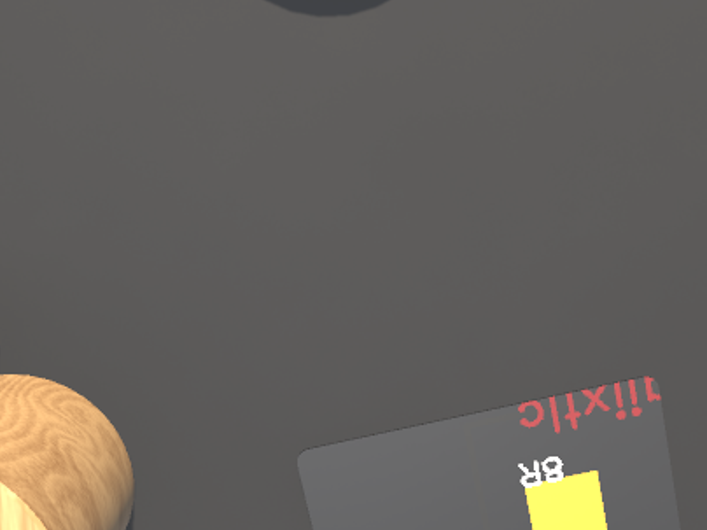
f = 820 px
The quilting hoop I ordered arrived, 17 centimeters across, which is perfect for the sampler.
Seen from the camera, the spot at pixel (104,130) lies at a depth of 18 centimeters.
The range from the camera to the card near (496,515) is 19 centimeters.
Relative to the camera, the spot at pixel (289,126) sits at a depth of 18 centimeters.
